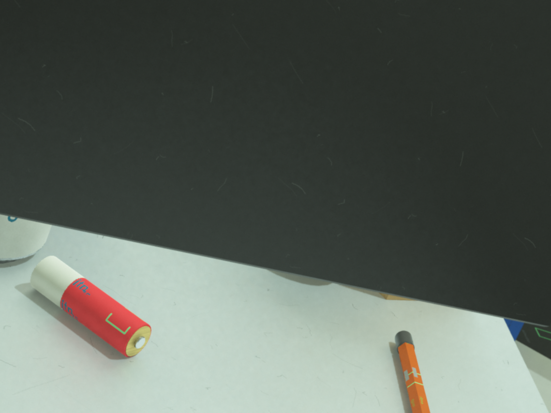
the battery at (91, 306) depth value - 22 in
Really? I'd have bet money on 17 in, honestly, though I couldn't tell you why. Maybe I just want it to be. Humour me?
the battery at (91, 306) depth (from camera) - 22 in
